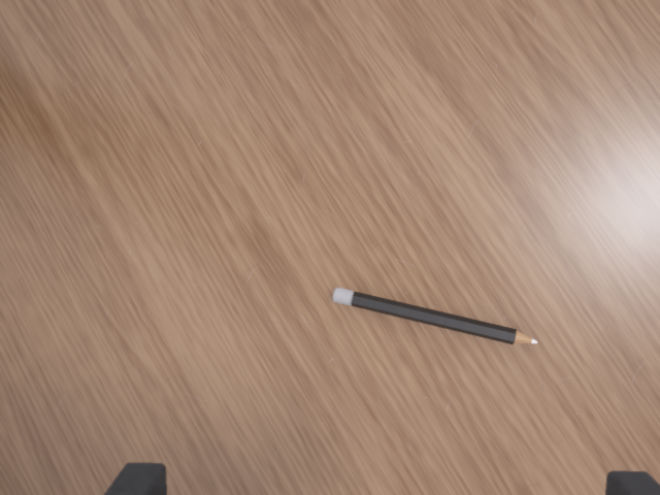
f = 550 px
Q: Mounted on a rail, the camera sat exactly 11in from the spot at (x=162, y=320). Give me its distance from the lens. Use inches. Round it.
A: 11in
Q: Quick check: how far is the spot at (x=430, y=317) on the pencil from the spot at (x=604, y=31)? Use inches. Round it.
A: 6in
